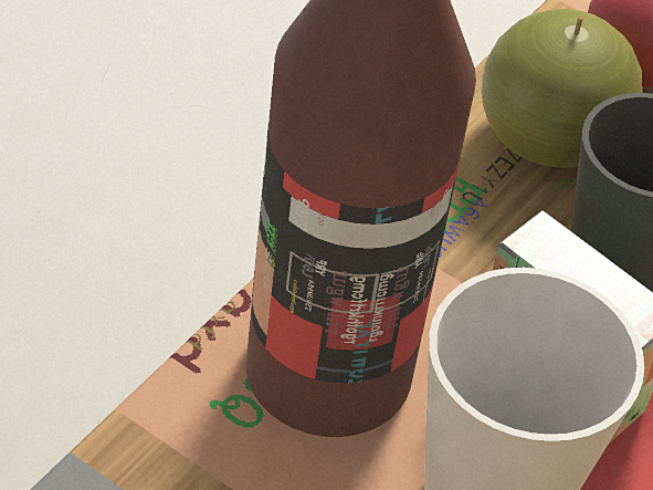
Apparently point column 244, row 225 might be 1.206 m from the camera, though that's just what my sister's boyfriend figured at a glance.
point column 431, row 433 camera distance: 0.702 m
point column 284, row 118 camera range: 0.653 m
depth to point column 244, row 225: 1.676 m
